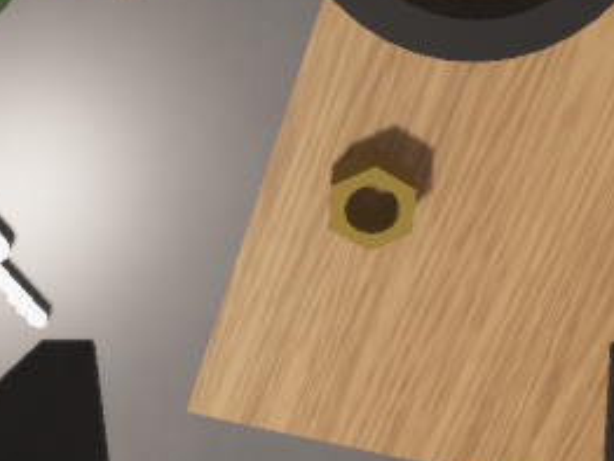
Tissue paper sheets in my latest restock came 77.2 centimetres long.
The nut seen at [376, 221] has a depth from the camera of 31.5 centimetres.
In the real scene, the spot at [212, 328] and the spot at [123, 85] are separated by 9 centimetres, point to point.
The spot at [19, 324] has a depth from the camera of 34.7 centimetres.
